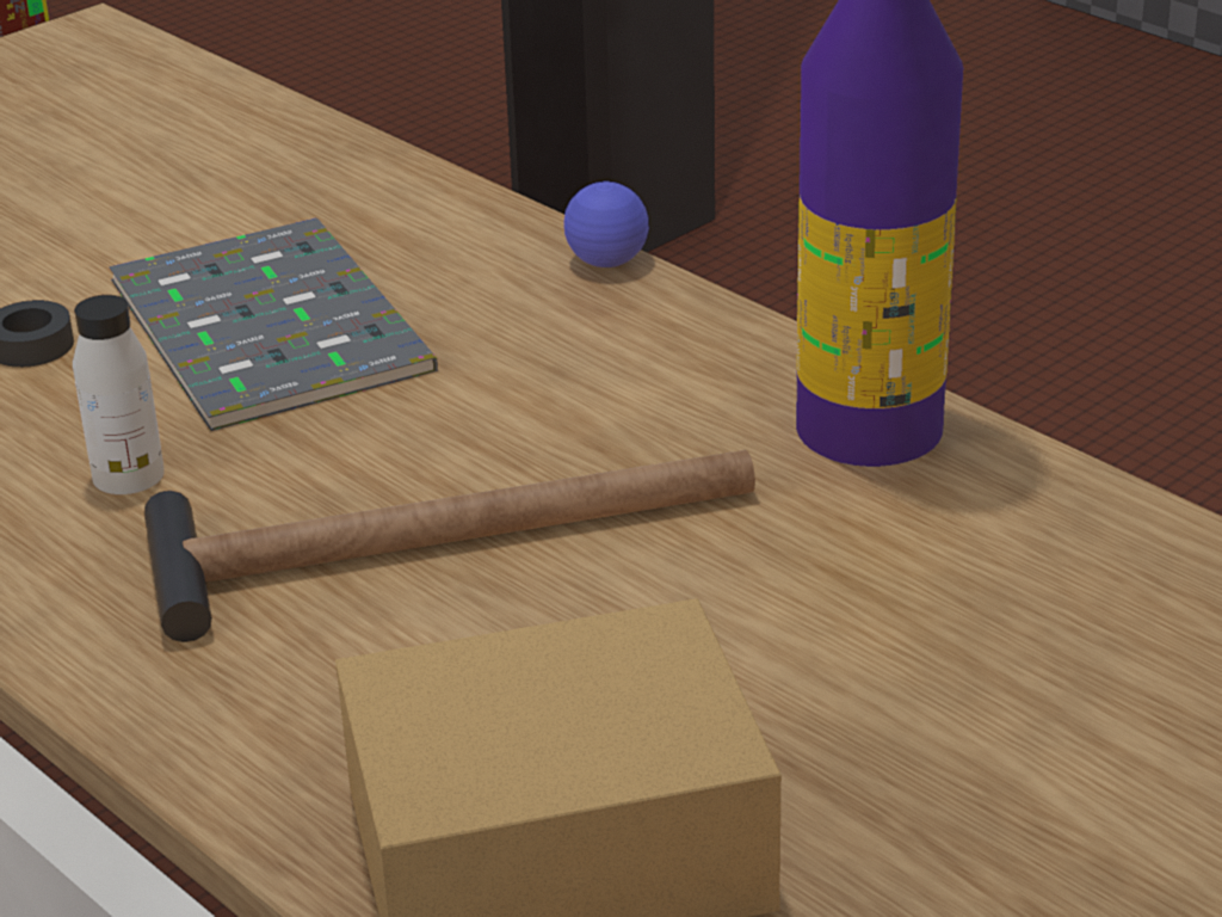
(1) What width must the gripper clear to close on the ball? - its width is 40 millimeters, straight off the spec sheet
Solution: 40 millimeters
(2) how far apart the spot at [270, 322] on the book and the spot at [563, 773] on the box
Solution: 422 millimeters
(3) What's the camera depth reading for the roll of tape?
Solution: 1111 millimeters
